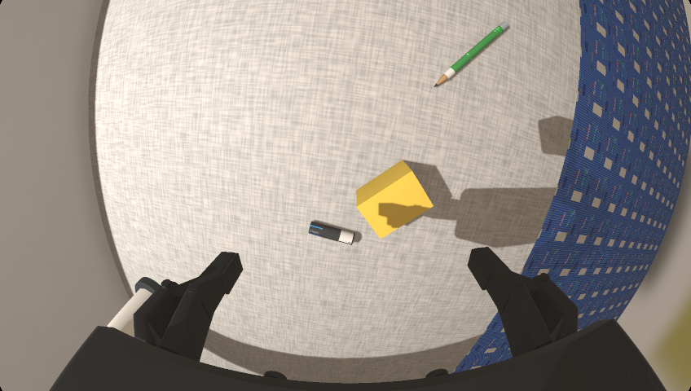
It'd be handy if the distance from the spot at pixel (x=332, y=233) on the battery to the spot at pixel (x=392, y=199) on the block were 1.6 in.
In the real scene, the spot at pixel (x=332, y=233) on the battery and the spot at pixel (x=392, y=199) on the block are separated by 3.3 in, point to point.
